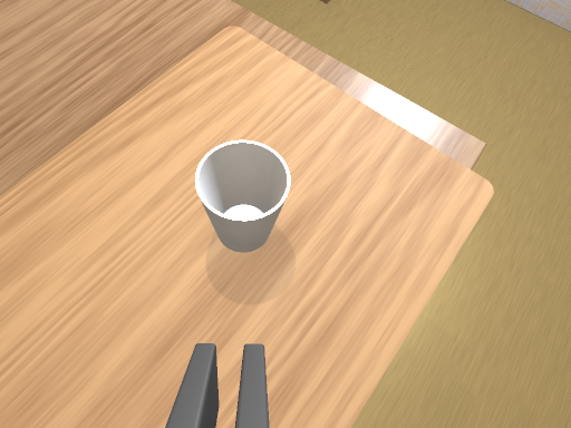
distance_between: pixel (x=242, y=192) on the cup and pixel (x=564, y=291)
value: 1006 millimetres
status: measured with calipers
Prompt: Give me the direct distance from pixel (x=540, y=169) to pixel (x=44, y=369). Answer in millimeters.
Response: 1302

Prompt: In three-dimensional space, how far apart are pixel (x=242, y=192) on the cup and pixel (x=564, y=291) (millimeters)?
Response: 1006

